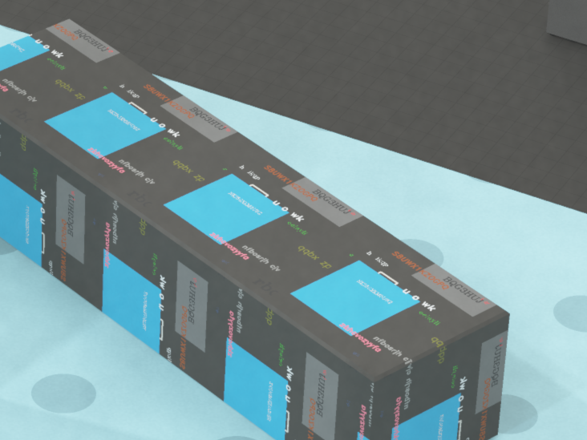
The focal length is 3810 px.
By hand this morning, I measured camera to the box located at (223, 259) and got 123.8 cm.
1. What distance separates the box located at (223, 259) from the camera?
123.8 cm
